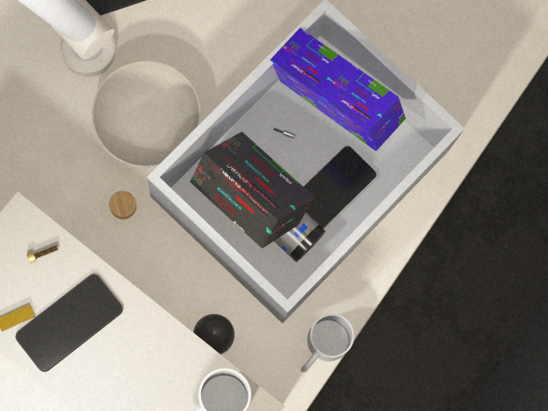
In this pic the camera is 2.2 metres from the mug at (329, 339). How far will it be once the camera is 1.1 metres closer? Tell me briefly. Going by the figure you gave, it's 1.1 metres.
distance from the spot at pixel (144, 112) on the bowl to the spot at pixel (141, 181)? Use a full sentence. Taking depth into account, the spot at pixel (144, 112) on the bowl and the spot at pixel (141, 181) are 0.1 metres apart.
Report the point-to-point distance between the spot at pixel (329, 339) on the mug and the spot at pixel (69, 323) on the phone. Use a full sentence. From the spot at pixel (329, 339) on the mug to the spot at pixel (69, 323) on the phone it is 0.4 metres.
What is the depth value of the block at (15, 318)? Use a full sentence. The distance between the lens and the block at (15, 318) is 1.9 metres.
